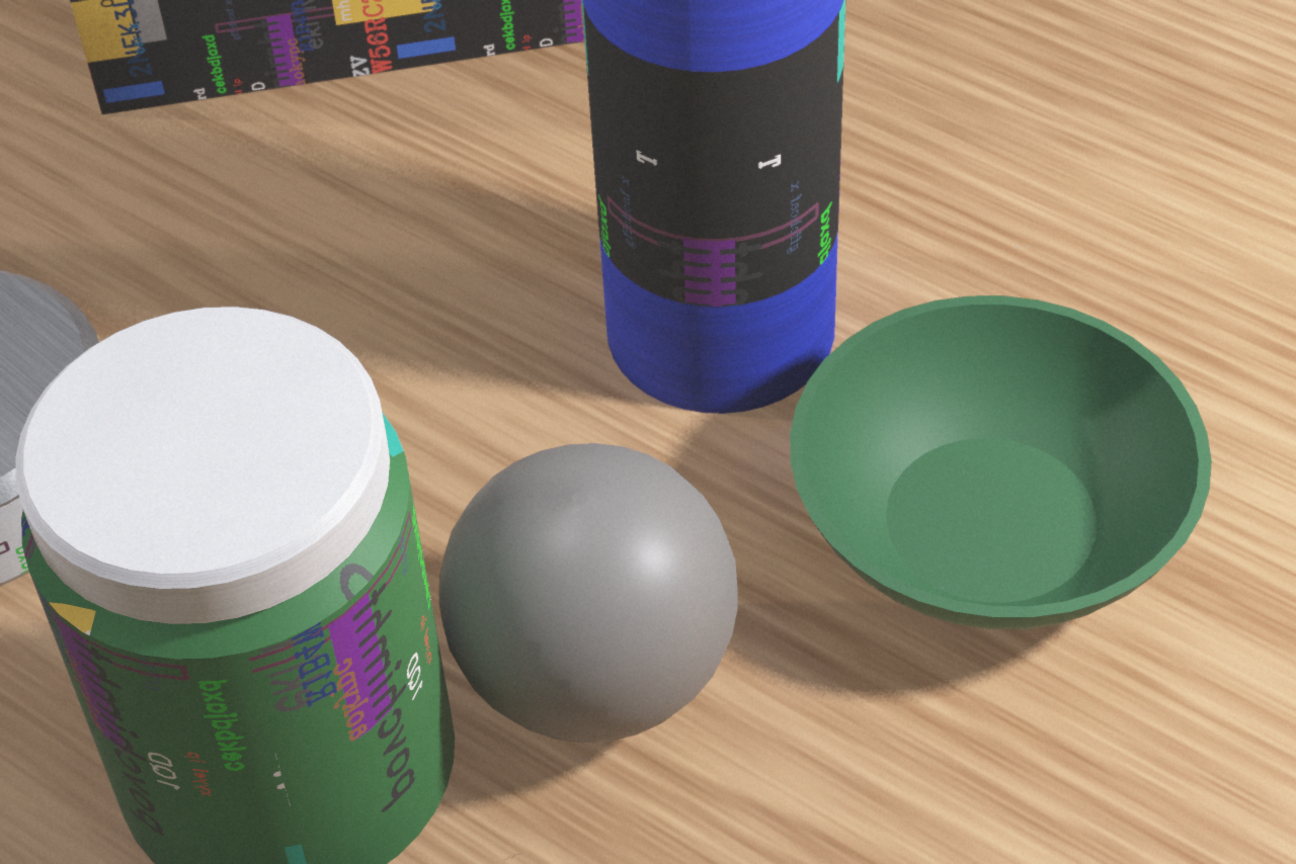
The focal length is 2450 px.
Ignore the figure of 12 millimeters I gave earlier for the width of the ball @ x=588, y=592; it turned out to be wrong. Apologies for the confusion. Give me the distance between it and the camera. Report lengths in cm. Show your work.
Actual size ≈ 6.5 cm
Opposite edges: (439, 592), (736, 592)
Size in pixels = 736 - 439 = 297 px
Distance = focal length * actual size / size in pixels = 2450 * 6.5 / 297 = 53.6 cm
